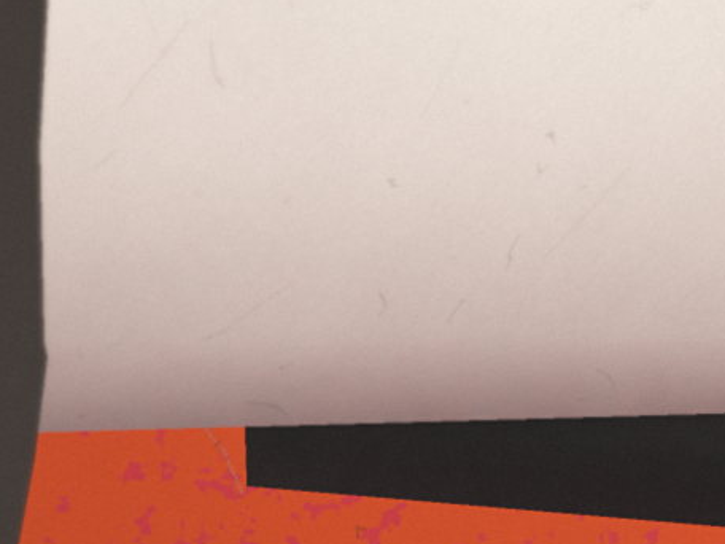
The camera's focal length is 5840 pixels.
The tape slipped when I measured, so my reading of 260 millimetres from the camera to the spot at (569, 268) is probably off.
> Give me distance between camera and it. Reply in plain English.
393 millimetres from the camera.
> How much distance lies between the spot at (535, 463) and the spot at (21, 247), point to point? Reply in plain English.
Around 136 millimetres, point to point.
